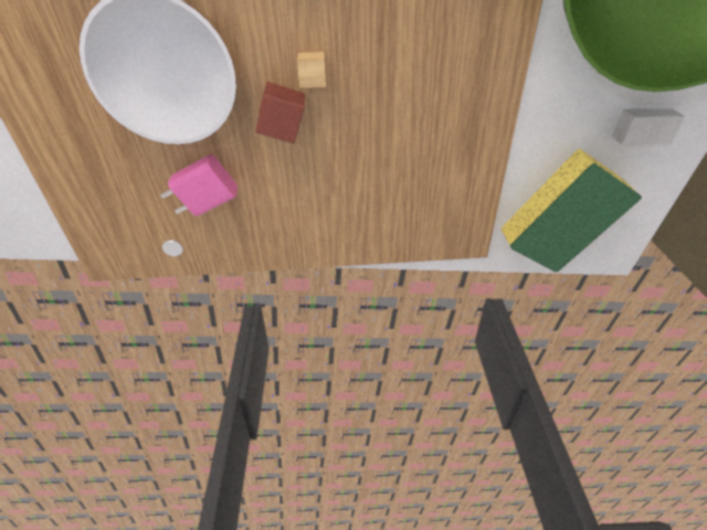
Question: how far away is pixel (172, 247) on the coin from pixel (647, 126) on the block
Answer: 45.8 cm.

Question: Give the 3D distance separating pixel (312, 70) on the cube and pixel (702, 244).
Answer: 145.6 cm.

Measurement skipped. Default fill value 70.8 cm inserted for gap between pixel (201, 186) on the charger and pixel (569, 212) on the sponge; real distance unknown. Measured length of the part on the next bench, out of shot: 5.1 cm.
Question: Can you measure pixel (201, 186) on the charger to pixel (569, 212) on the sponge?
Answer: 33.9 cm.

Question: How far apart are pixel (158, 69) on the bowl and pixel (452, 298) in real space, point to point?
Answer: 152.1 cm.

